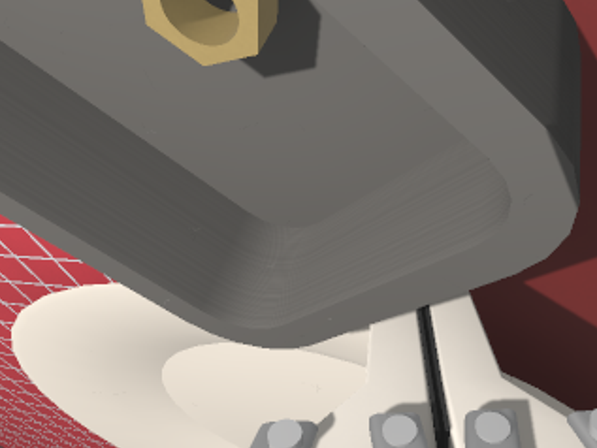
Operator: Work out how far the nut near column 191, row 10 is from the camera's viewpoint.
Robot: 9 centimeters.
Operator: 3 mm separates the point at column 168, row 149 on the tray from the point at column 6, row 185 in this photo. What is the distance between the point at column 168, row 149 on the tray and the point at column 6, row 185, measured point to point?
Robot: I think there's been a mix-up: it looks like 3 centimeters, not 3 mm.
